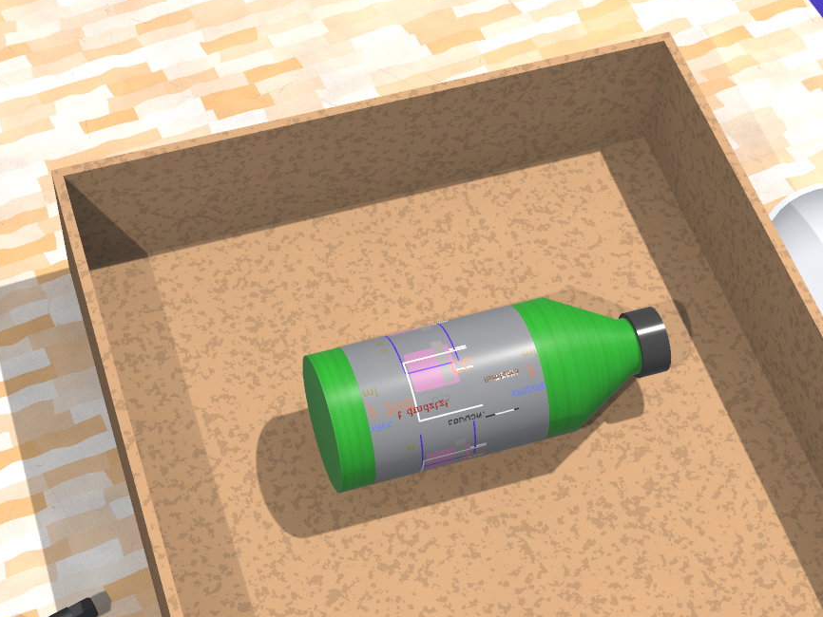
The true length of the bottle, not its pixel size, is 6.4 in.
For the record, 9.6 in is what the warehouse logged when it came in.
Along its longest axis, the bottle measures 9.6 in.
